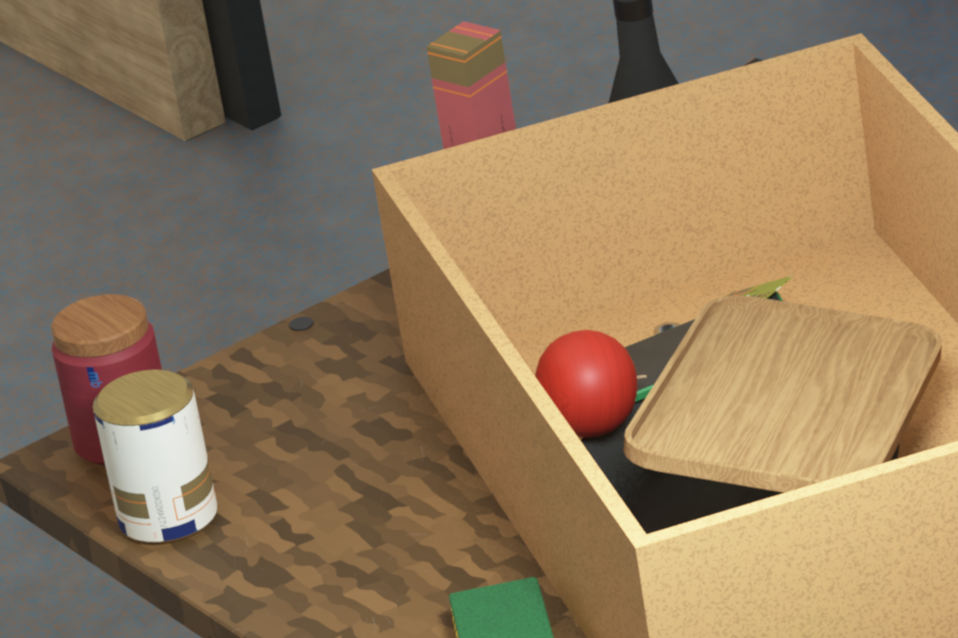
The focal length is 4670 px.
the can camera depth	3.38 m
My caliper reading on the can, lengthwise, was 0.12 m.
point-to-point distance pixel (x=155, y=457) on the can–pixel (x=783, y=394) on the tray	0.44 m
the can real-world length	0.12 m
